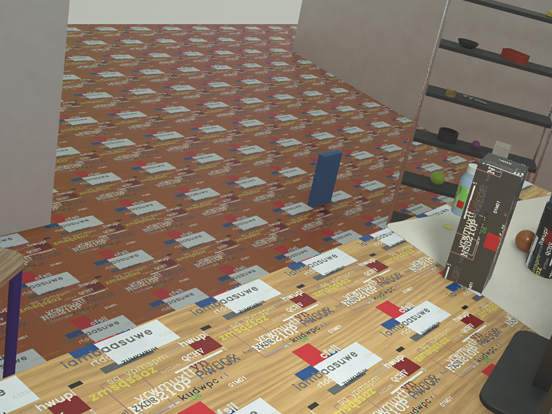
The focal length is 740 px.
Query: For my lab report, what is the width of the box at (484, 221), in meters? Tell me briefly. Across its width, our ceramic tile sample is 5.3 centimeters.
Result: Maybe 0.076 m.
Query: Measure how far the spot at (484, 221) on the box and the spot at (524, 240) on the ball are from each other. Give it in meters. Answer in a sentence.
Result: My estimate is 0.234 m.
